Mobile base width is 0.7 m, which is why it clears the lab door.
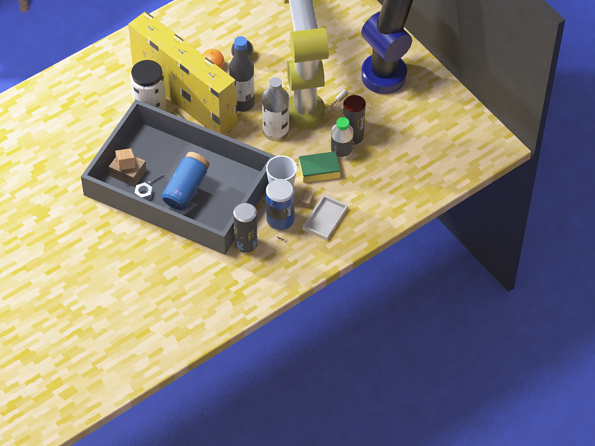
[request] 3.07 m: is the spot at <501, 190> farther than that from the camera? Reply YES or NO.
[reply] YES
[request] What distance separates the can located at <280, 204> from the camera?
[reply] 4.16 m
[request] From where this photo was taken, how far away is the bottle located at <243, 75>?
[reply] 4.34 m
